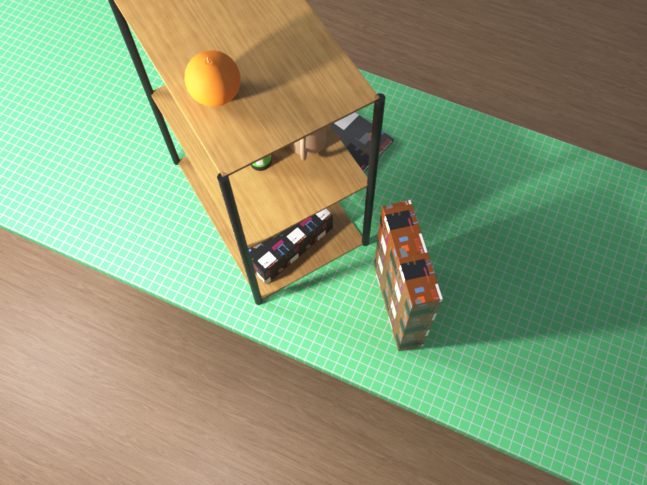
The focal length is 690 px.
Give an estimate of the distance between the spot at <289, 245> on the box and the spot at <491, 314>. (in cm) 46 cm
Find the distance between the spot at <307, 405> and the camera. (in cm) 232 cm
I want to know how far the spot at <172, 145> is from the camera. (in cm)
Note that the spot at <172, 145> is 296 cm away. 296 cm
